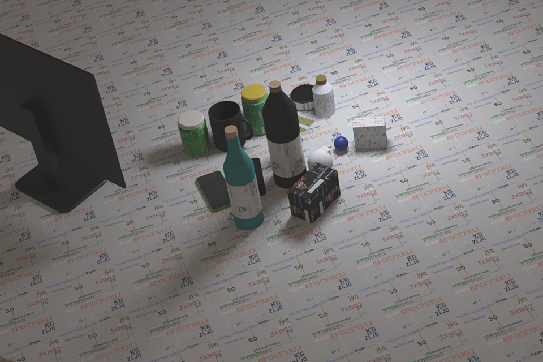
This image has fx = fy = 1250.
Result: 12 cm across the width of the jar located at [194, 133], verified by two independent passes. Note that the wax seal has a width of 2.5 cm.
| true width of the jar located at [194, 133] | 12 cm |
